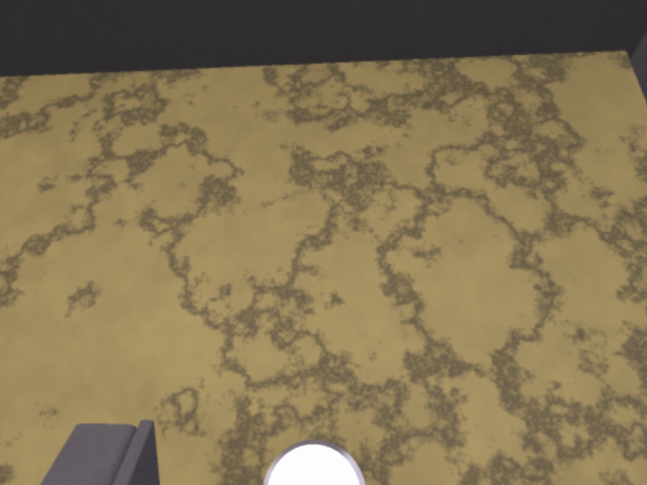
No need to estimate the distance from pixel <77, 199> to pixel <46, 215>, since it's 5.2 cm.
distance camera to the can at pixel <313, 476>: 42.8 cm.
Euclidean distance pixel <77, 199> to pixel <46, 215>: 5.2 cm.
